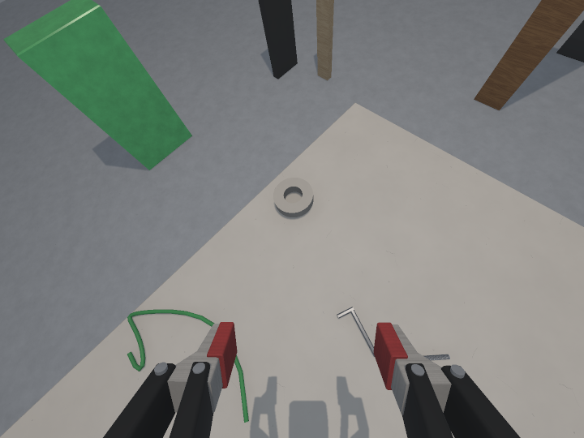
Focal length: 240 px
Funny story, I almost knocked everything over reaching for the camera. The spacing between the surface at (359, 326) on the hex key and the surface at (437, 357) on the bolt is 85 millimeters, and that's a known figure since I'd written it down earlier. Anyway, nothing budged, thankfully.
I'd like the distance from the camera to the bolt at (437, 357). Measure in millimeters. 262 millimeters from the camera.
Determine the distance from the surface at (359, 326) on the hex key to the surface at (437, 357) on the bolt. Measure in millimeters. The stated value is 85 millimeters.
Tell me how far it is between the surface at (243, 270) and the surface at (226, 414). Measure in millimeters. Straight line: 161 millimeters.
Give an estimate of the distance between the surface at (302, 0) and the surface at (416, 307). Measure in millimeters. Straight line: 2089 millimeters.
